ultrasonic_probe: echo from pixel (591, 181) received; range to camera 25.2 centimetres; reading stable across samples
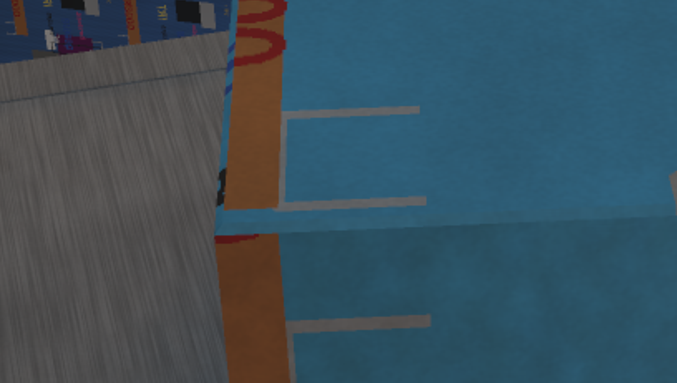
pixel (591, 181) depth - 25.2 centimetres
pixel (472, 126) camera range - 26.4 centimetres
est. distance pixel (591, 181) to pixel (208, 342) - 20.2 centimetres
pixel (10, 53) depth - 120.5 centimetres
